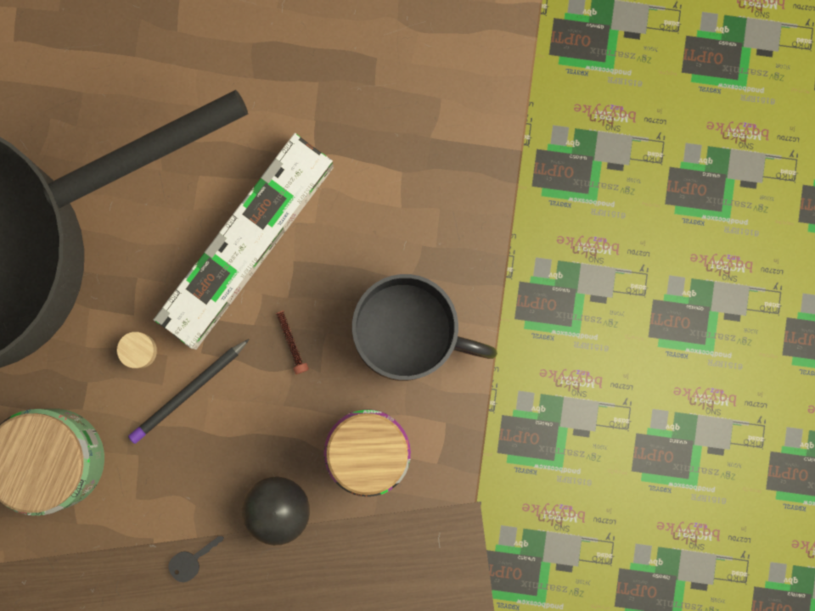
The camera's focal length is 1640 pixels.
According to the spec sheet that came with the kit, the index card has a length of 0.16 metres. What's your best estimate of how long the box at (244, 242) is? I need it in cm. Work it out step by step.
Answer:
Distance ≈ 136.2 cm
Edges: (174, 335), (315, 147)
Size in the image = √((315 - 174)² + (335 - 147)²) = 235 px
Actual size = distance × size in the image / focal length = 136.2 × 235 / 1640 = 19.5 cm
